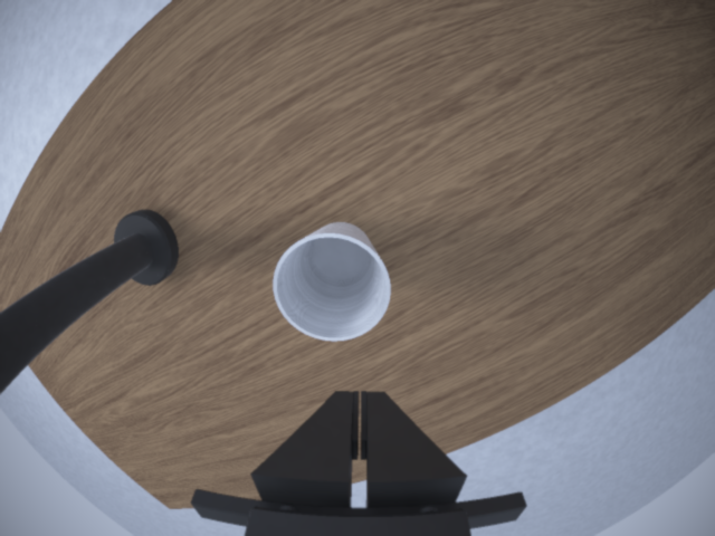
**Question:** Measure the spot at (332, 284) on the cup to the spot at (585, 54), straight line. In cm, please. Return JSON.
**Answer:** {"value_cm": 38.1}

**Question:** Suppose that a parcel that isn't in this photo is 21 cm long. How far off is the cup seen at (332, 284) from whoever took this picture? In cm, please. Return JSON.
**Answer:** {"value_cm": 33.8}

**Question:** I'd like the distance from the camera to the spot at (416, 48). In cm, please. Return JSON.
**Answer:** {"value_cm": 26.5}

